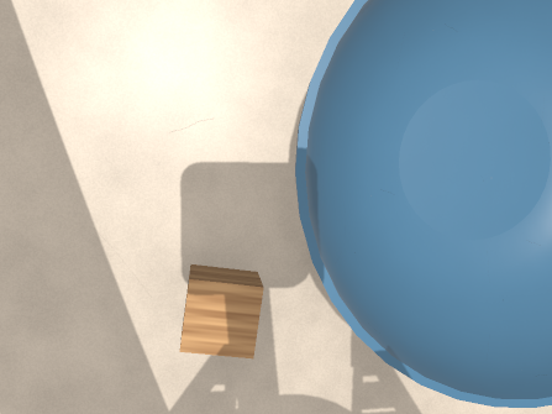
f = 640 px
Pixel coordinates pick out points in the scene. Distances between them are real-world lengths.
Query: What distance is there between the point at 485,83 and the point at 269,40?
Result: ~8.8 centimetres
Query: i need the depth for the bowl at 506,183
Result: ~26 centimetres
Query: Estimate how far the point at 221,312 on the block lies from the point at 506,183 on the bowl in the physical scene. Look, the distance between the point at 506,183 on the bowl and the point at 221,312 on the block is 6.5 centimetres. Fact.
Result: 6.5 centimetres
